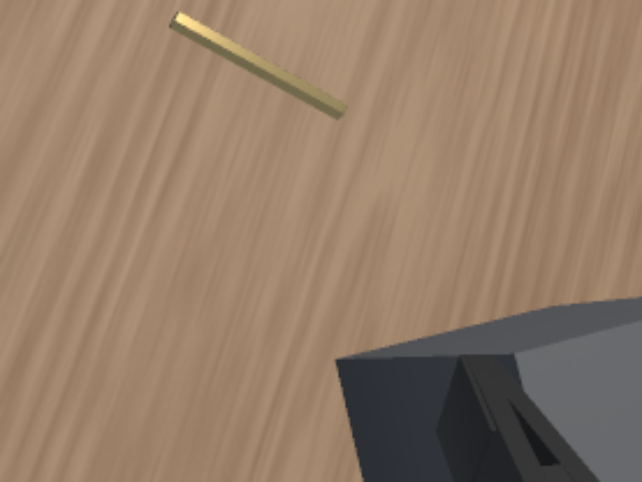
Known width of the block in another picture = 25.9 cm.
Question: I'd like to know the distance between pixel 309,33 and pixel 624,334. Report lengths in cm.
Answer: 9.9 cm.

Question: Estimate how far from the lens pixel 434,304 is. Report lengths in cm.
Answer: 21.5 cm.

